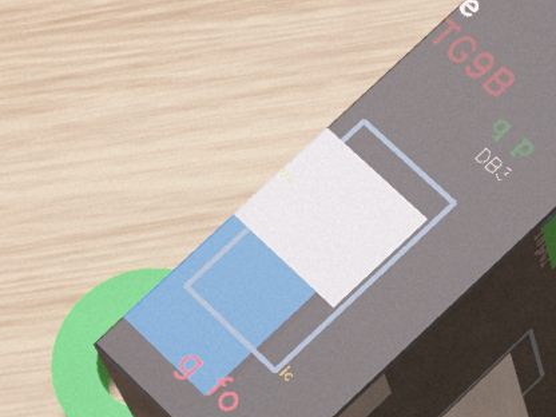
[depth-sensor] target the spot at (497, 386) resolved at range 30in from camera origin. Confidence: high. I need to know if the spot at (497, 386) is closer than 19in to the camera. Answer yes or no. no
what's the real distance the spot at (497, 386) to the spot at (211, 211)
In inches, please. 6in
